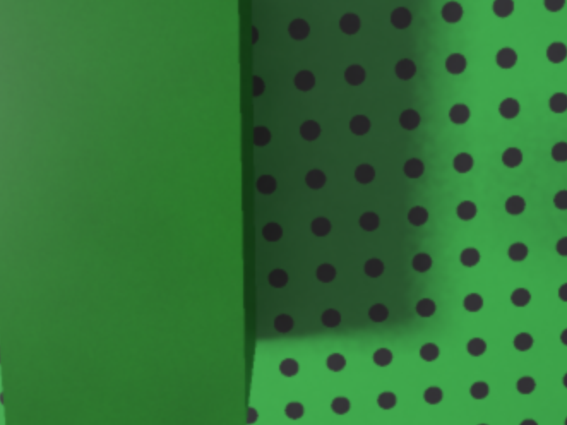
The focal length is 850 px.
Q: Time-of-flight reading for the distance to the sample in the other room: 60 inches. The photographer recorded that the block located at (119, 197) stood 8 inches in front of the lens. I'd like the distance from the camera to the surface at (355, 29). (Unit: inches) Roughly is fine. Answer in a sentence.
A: The surface at (355, 29) is at a depth of 10 inches.
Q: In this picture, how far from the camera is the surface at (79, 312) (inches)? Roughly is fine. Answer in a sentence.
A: The distance between the lens and the surface at (79, 312) is 8 inches.
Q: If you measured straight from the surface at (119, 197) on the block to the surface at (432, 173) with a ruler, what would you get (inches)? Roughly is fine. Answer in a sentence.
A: The segment joining the surface at (119, 197) on the block and the surface at (432, 173) has a length of 4 inches.
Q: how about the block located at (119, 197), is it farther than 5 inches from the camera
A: yes
